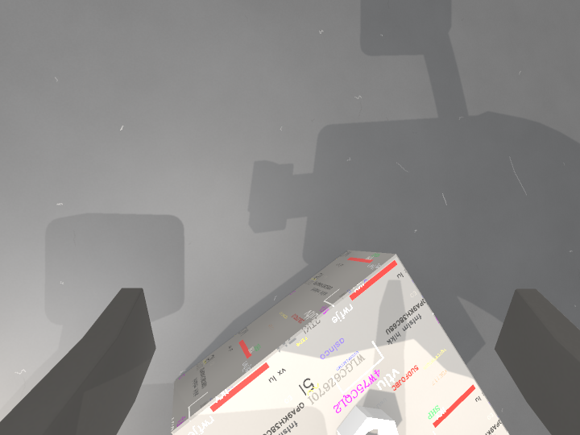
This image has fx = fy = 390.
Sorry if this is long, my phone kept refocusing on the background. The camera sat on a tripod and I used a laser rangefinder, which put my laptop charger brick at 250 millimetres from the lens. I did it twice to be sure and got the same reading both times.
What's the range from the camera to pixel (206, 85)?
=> 188 millimetres
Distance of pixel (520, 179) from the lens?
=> 235 millimetres
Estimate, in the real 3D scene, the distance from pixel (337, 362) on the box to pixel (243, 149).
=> 107 millimetres
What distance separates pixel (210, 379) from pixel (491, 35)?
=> 246 millimetres
